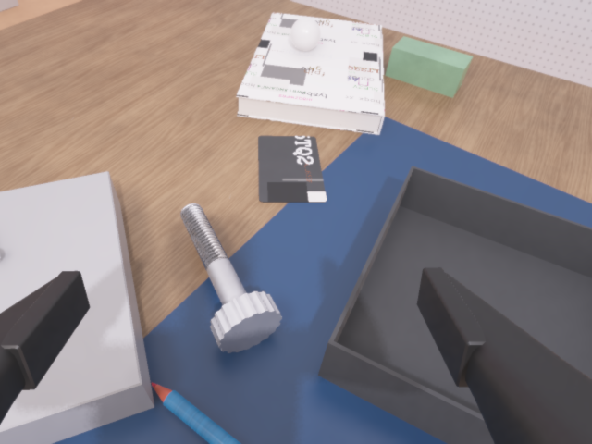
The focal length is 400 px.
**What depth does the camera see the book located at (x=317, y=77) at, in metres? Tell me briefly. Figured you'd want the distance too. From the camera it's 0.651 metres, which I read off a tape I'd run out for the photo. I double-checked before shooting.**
0.651 metres.

